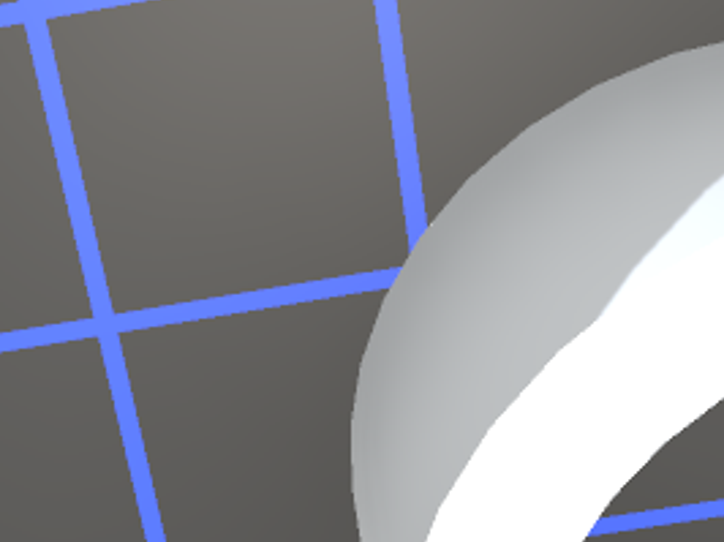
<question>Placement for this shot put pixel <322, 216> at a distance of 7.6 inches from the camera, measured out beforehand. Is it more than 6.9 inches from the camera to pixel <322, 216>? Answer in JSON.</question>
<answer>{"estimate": true}</answer>
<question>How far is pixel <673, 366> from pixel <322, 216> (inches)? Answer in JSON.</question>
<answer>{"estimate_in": 2.6}</answer>
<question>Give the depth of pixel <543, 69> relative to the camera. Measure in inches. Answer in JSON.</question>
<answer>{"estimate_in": 7.4}</answer>
